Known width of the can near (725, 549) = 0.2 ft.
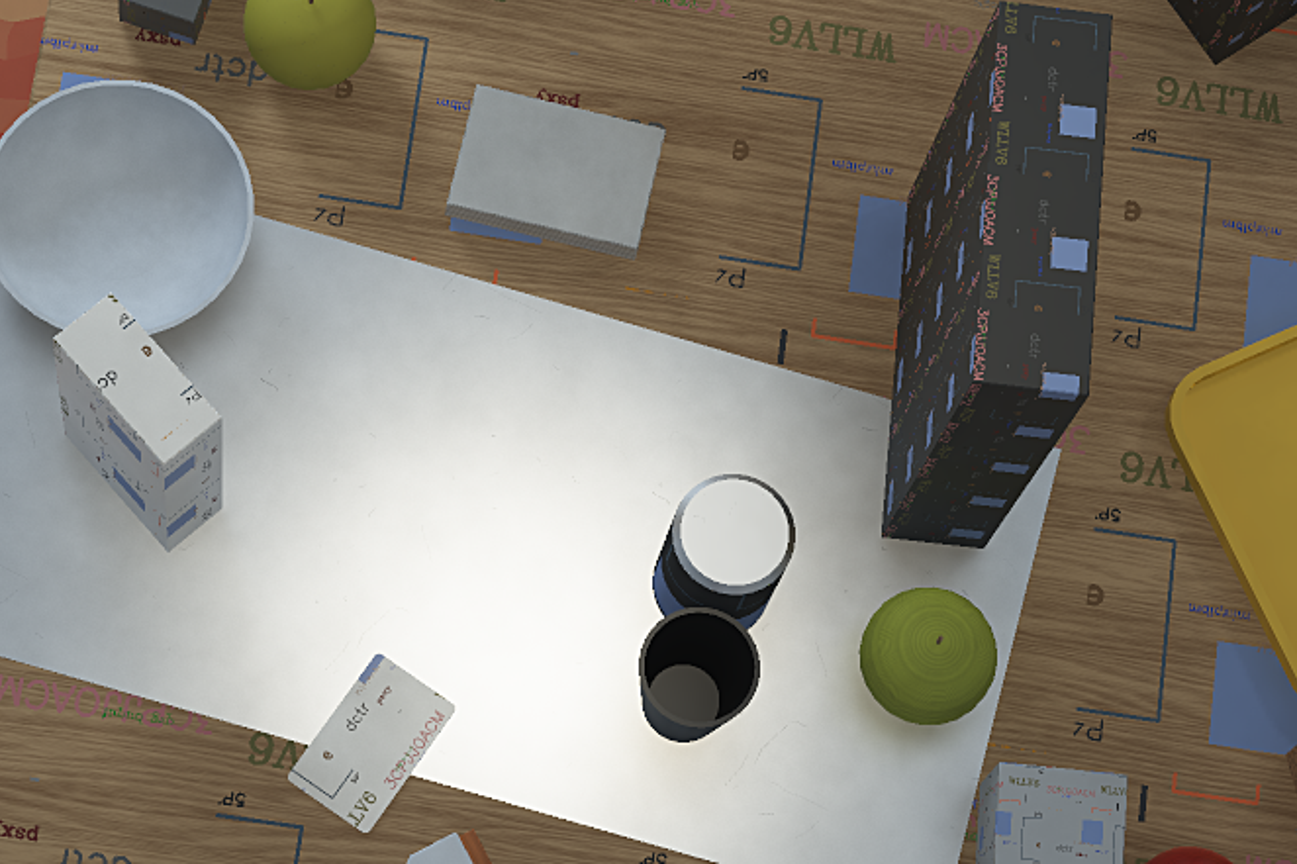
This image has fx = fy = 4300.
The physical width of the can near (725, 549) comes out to 0.2 ft.
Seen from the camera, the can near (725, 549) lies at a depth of 7.1 ft.
